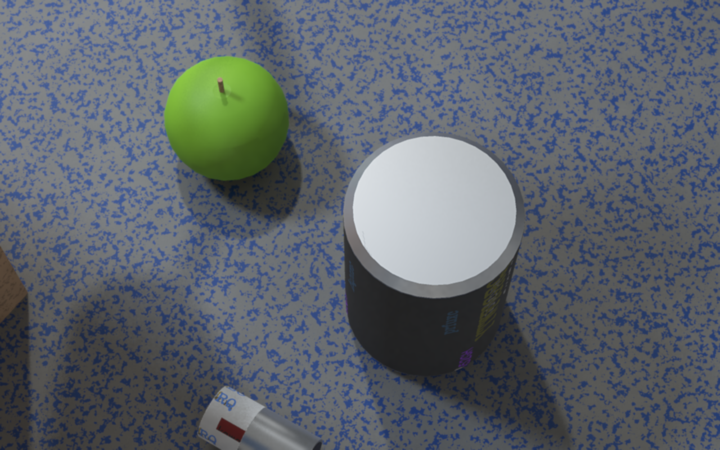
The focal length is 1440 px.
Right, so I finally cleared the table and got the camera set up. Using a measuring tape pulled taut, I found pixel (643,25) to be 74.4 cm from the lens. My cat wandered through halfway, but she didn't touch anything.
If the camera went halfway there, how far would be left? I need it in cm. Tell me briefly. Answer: That would be 37.2 cm.
